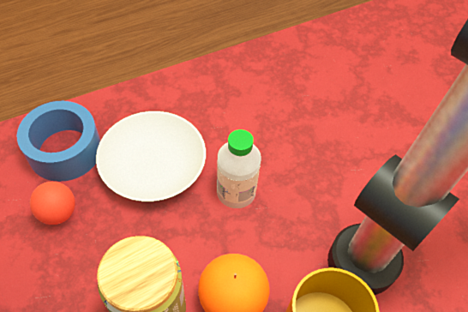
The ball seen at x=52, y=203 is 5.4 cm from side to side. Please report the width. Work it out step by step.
Actual size ≈ 5.4 cm (your figure)
Answer: 5.4 cm
